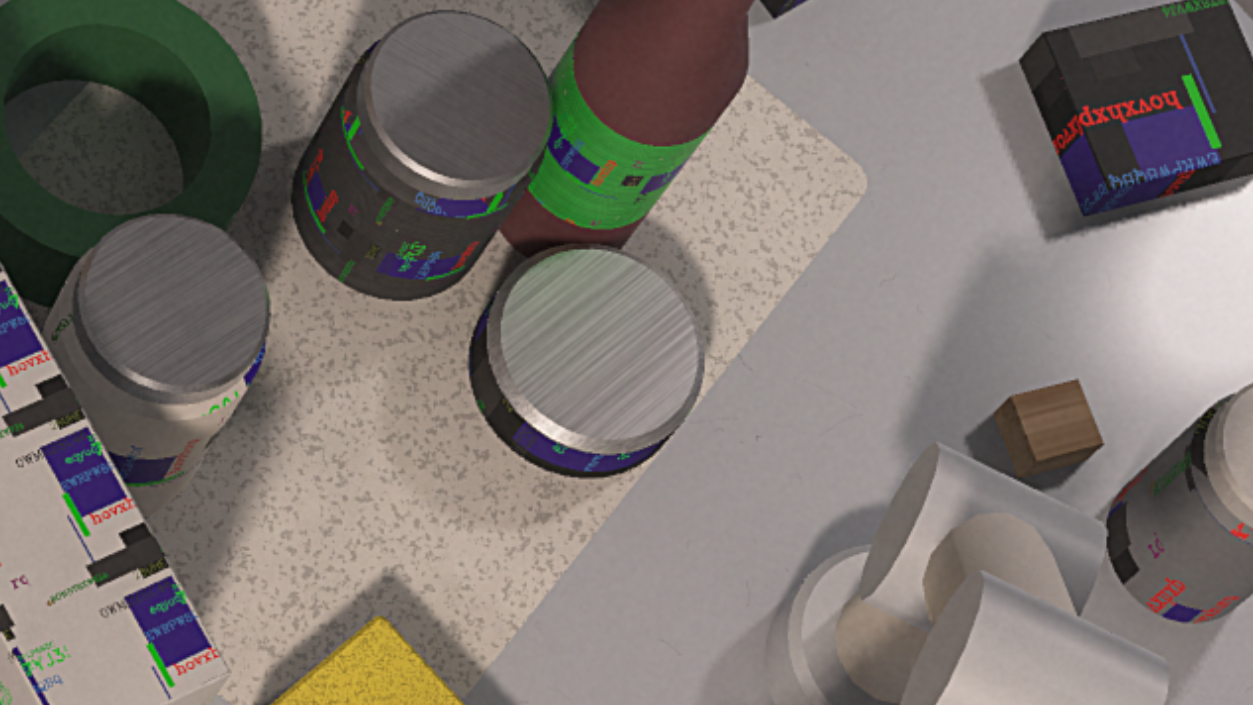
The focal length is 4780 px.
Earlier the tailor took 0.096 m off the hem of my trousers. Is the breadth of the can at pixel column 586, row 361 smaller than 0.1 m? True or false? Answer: true
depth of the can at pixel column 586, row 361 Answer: 1.78 m
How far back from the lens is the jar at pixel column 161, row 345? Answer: 1.62 m
